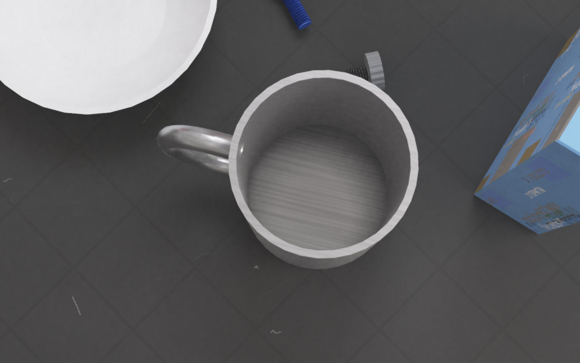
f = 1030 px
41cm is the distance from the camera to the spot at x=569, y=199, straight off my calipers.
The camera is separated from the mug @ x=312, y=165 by 51cm.
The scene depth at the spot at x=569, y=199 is 41cm.
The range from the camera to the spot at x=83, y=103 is 49.1cm.
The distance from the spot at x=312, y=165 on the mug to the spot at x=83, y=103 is 11.5cm.
